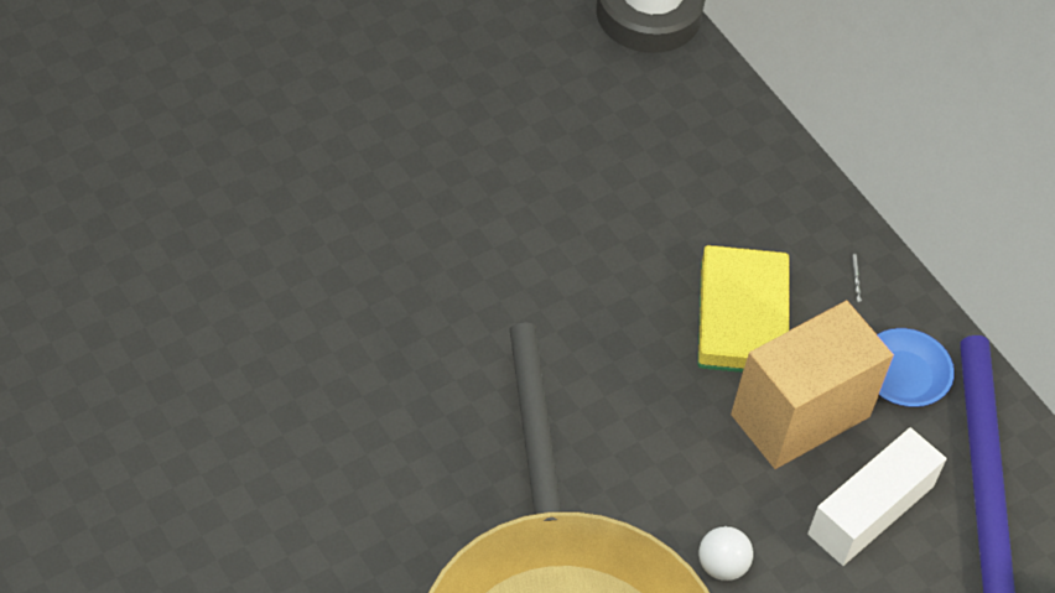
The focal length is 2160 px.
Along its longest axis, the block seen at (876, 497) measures 0.4 ft.
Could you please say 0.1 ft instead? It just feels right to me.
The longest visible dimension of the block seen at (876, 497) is 0.4 ft.
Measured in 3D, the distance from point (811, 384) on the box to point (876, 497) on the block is 0.3 ft.
